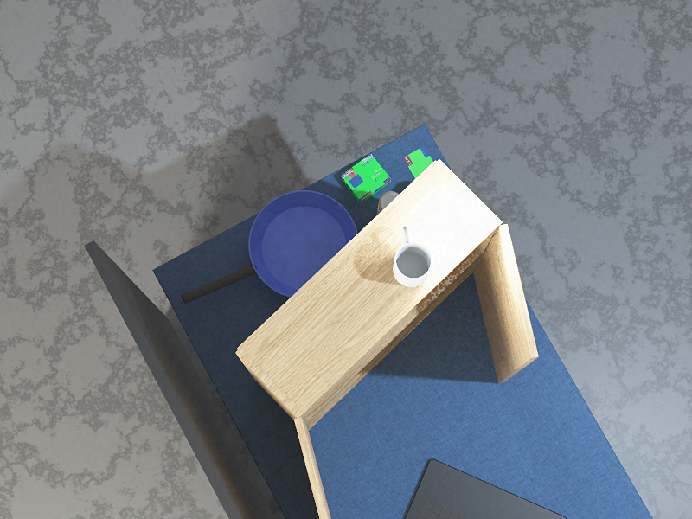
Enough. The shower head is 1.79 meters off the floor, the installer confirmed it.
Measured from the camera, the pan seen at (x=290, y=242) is 3.16 meters away.
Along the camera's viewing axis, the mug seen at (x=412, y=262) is 2.59 meters out.
